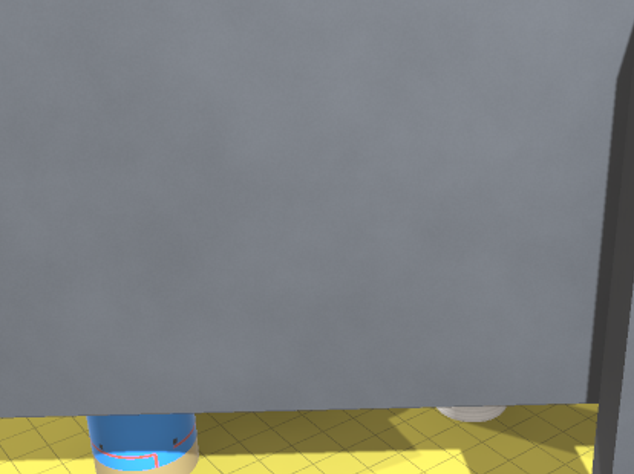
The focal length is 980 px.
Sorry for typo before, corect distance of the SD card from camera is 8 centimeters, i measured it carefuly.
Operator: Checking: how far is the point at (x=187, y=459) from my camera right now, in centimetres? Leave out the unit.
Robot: 54.3
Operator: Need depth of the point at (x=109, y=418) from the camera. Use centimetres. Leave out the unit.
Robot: 51.6
